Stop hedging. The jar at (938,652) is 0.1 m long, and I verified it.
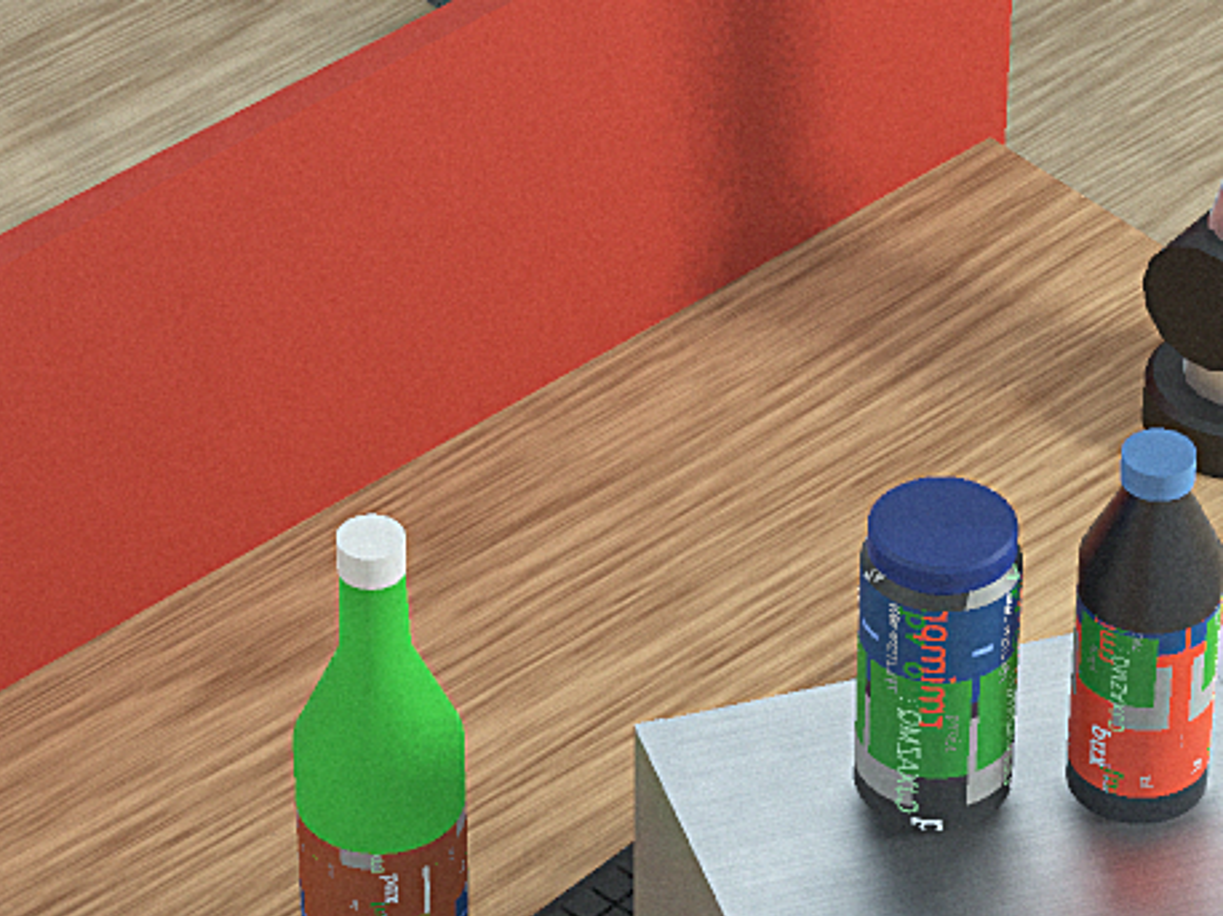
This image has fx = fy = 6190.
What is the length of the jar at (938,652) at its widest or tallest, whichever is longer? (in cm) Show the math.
Actual span ≈ 10.0 cm (as stated)
Answer: 10.0 cm
